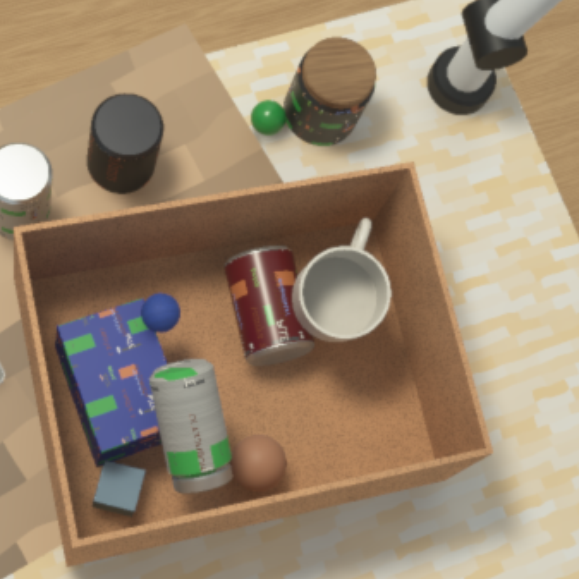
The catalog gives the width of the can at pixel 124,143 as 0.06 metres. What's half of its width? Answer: 0.03 metres
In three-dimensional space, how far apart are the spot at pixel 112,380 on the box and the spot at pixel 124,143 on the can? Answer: 0.21 metres
